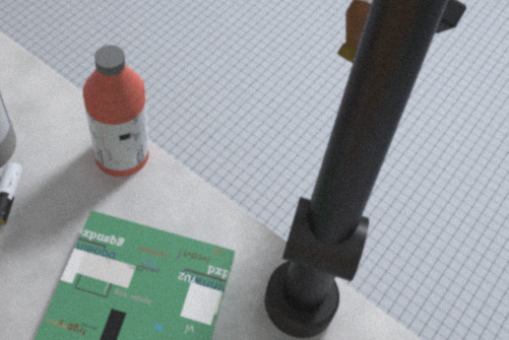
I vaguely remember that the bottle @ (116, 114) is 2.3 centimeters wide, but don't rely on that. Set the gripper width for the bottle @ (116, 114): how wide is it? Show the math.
Depth ≈ 69.9 cm
Endpoints: (87, 114), (145, 107)
Size in pixels = √((145 − 87)² + (114 − 107)²) = 58 px
Focal length ≈ 660 px
Real size = depth × size in pixels ÷ focal length = 69.9 × 58 ÷ 660 = 6.1 cm
